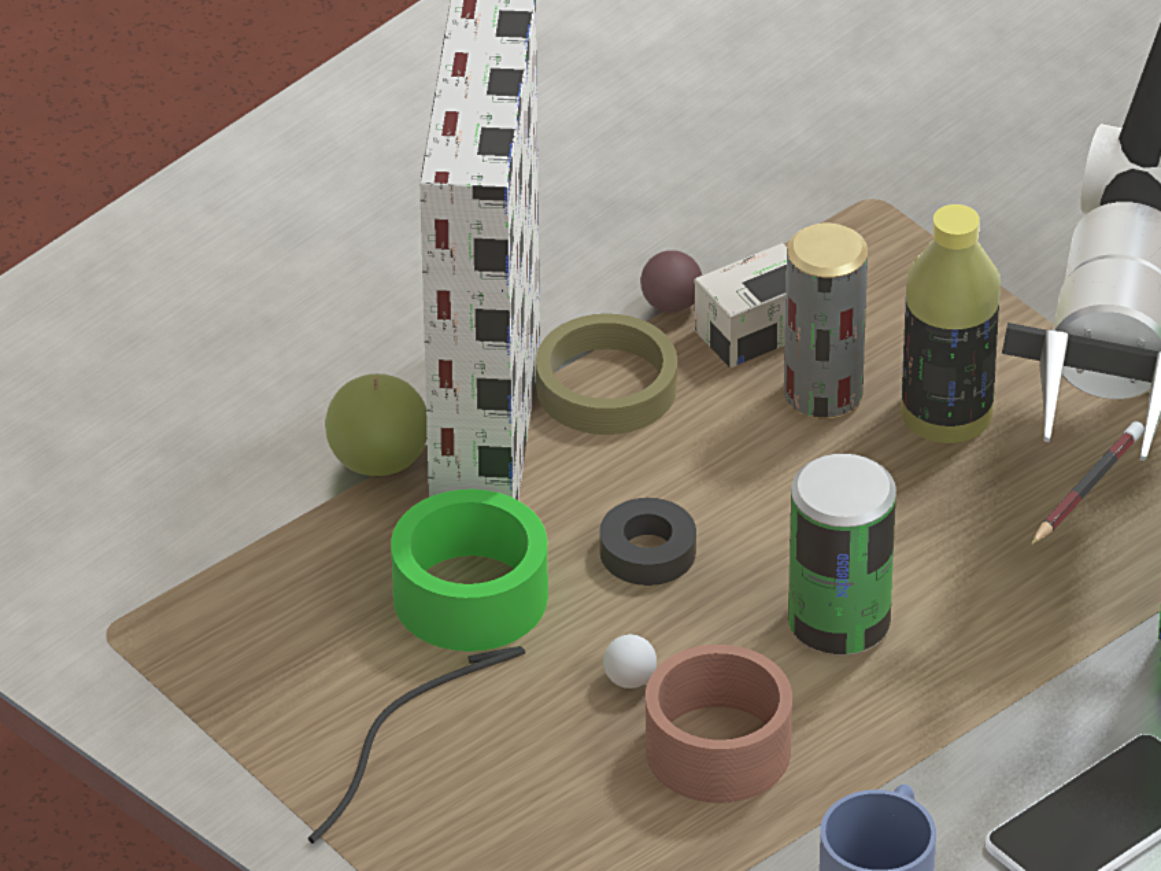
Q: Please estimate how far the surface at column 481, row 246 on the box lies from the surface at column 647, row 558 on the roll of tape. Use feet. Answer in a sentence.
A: It comes to 0.8 ft.
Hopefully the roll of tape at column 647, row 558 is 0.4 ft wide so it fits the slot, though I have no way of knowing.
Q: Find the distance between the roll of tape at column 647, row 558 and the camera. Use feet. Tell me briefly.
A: 12.4 ft.
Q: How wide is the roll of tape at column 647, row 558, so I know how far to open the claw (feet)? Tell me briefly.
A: Close to 0.2 ft.
